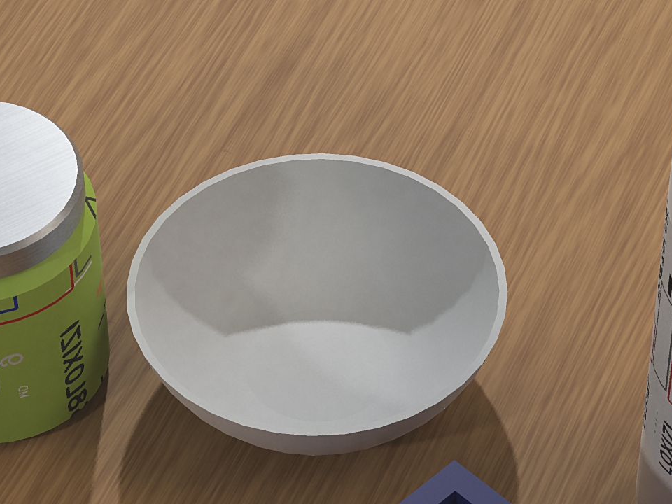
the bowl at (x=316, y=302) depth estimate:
112.3 centimetres
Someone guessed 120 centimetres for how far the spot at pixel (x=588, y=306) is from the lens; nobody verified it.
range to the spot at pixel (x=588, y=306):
112.7 centimetres
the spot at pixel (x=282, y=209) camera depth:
112.4 centimetres
